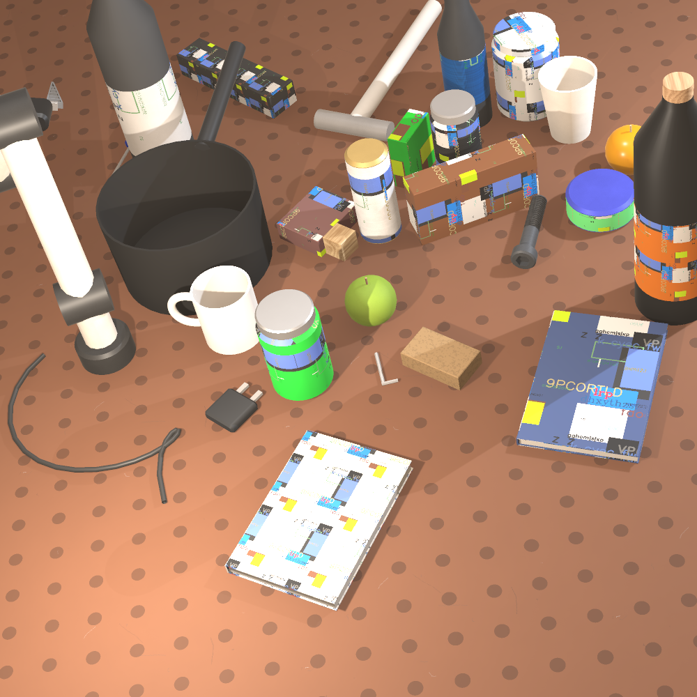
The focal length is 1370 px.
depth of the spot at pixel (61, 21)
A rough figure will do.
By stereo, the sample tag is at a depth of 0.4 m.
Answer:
2.2 m
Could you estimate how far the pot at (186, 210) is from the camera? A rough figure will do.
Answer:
1.8 m
